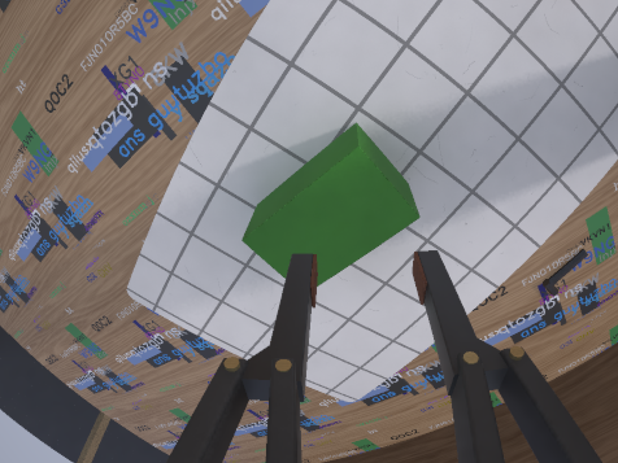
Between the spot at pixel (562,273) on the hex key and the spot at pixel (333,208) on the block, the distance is 224 mm.
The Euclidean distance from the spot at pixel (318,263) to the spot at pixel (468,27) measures 178 mm.
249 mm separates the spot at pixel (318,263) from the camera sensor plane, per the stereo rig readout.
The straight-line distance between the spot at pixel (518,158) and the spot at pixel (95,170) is 343 mm.
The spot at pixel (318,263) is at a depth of 249 mm.
